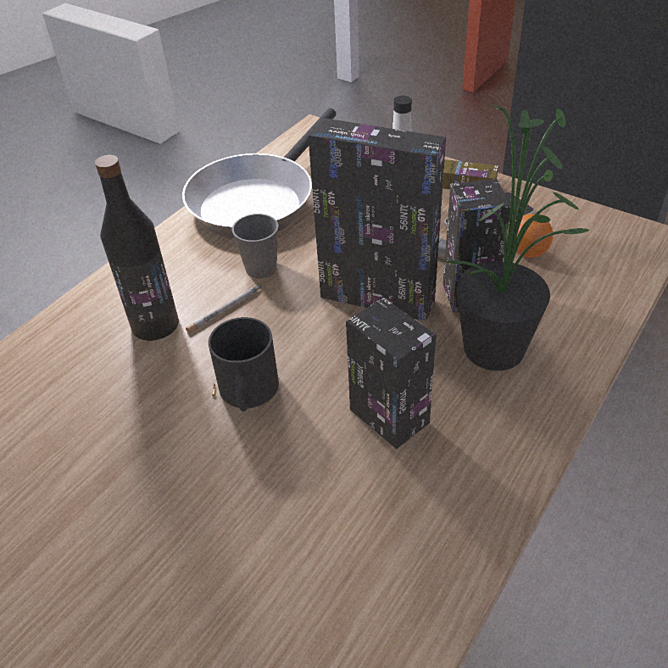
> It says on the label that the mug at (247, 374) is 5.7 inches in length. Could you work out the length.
5.7 inches
